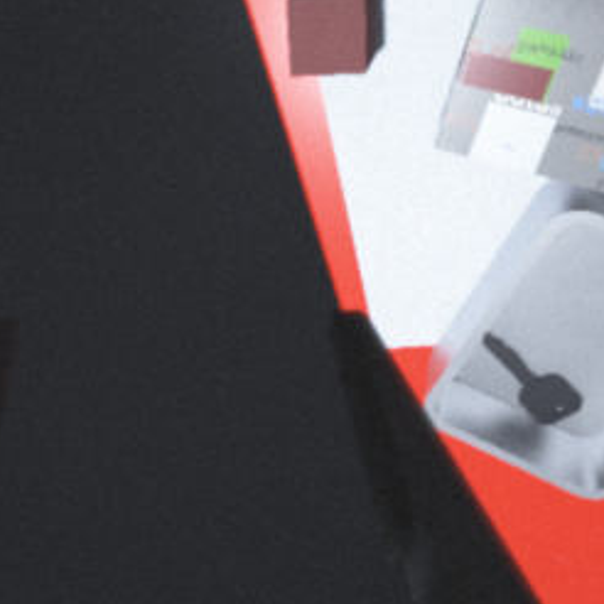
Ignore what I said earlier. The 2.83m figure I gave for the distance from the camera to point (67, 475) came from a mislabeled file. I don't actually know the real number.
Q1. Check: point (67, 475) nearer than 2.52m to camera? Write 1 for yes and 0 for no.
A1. 1

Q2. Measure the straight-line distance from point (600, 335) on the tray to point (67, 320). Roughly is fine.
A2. Approximately 1.14m

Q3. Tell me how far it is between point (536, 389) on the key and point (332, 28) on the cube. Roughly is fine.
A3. Approximately 0.17m

